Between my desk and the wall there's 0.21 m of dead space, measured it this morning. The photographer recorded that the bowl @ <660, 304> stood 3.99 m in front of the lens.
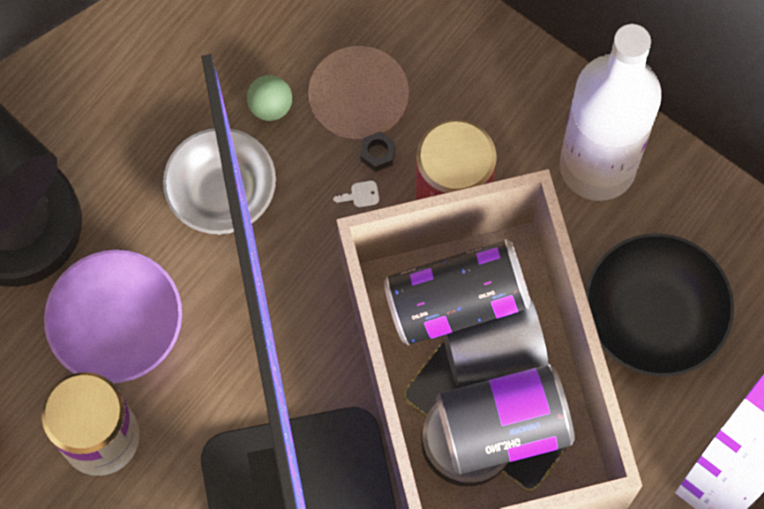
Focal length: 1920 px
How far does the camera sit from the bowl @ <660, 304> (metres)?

3.99

